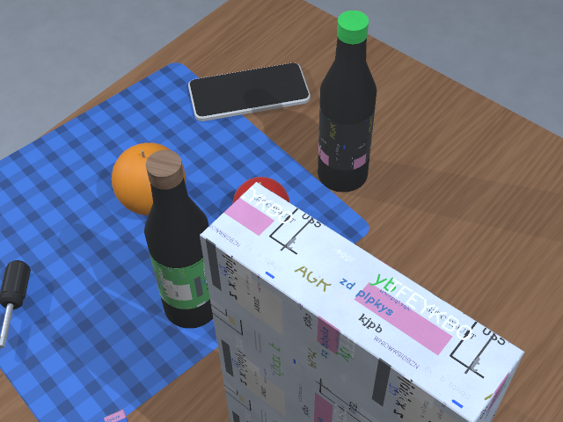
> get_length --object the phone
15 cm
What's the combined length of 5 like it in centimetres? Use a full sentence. It works out to 75 cm.
